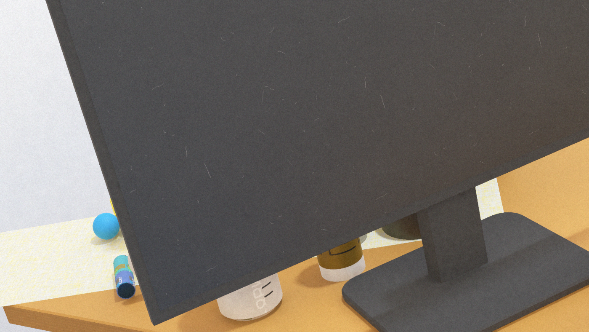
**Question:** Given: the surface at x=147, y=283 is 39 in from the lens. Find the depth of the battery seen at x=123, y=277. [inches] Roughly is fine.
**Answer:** 51 in

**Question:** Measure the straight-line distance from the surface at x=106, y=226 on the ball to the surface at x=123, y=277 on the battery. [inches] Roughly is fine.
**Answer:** 6 in

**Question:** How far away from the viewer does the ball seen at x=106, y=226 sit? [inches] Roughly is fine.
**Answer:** 57 in

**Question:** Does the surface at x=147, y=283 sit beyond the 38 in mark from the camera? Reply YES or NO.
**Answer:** YES

